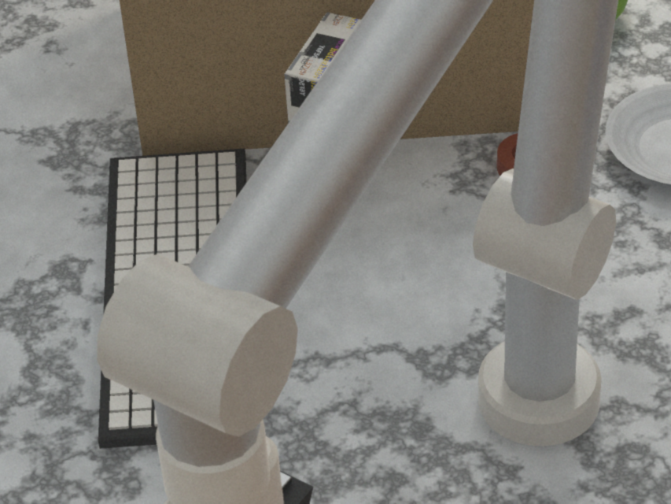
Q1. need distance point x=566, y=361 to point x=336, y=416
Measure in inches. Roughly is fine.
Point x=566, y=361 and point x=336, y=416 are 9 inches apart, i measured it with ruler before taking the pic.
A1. 9 inches.

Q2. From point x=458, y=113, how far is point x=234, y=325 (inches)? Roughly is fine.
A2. 38 inches.

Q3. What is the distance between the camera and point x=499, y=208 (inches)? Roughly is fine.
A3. 67 inches.

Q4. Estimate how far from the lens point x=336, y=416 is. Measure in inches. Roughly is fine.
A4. 74 inches.

